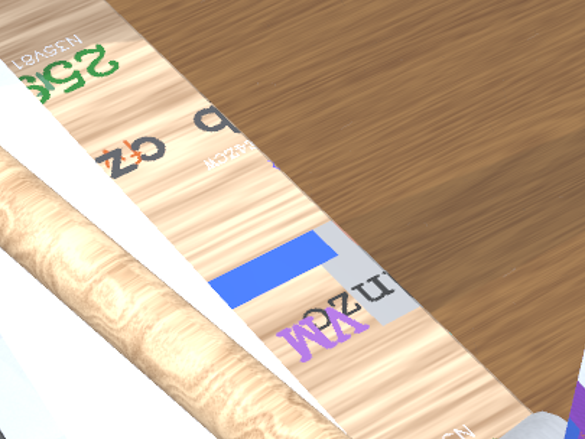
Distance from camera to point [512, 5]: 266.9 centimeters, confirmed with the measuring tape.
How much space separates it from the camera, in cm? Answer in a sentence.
The depth of point [512, 5] is 266.9 cm.

